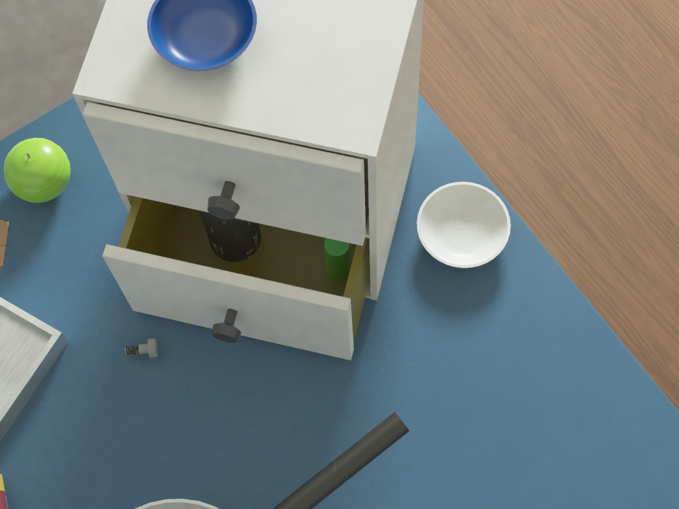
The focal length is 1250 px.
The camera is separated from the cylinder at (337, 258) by 1219 millimeters.
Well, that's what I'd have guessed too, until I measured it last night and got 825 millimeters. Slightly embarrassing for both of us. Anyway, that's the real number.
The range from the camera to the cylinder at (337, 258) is 825 millimeters.
